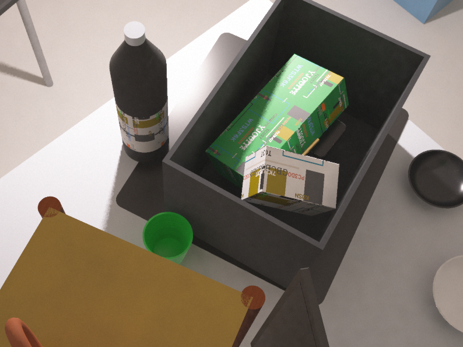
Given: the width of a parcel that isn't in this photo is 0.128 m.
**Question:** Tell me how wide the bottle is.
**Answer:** 0.084 m

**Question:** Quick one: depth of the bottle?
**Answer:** 0.872 m

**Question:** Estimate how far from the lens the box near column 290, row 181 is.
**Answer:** 0.819 m

